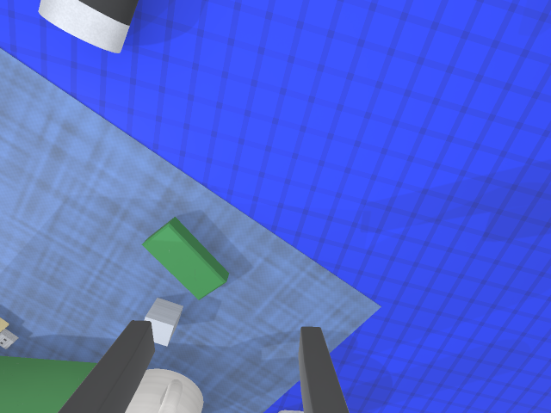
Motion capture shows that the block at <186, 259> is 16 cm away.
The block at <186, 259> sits 16 cm from the camera.
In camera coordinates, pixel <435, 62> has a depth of 13 cm.
